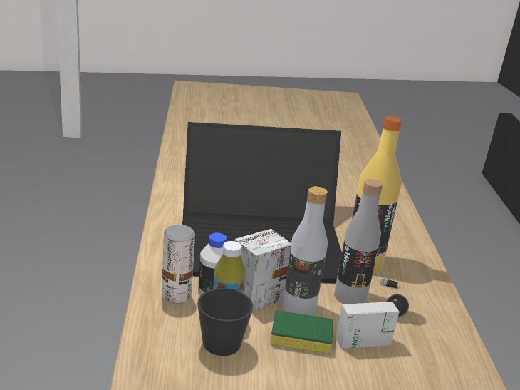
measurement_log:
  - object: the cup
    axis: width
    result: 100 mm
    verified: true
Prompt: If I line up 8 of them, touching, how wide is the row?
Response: 800 mm

